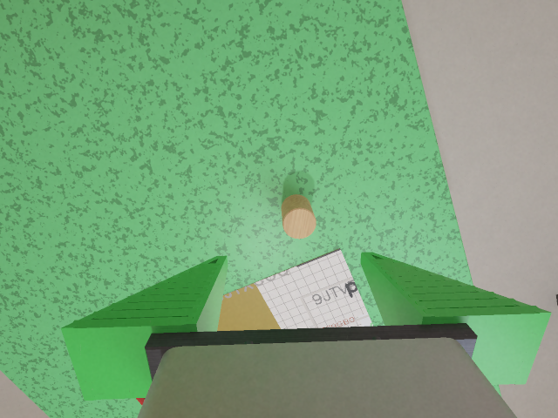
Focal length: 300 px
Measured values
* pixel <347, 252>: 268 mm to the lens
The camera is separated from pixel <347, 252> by 268 mm.
